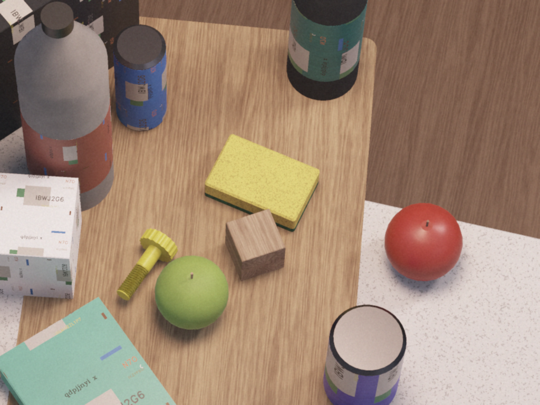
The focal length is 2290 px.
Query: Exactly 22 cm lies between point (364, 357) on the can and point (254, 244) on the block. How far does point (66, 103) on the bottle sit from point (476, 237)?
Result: 54 cm.
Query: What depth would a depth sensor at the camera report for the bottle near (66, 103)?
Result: 248 cm.
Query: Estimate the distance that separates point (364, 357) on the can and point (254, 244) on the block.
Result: 22 cm.
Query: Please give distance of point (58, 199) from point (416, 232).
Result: 41 cm.
